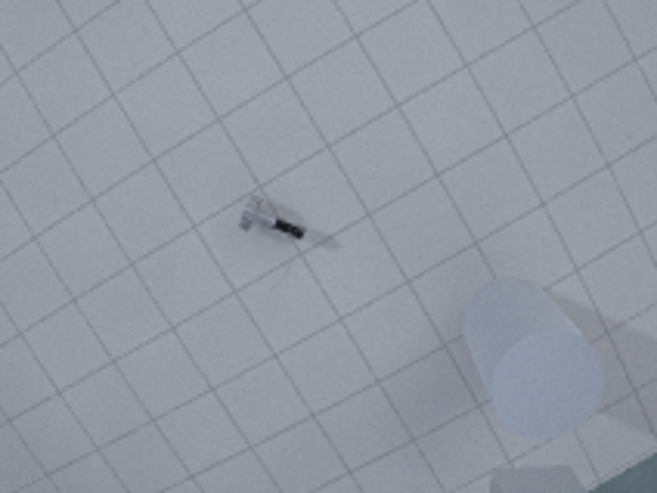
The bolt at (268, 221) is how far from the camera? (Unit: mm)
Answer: roughly 304 mm
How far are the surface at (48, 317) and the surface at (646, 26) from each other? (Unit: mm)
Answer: roughly 282 mm
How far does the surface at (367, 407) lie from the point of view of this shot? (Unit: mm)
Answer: roughly 329 mm
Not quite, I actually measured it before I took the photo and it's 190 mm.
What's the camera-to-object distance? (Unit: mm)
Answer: 190 mm
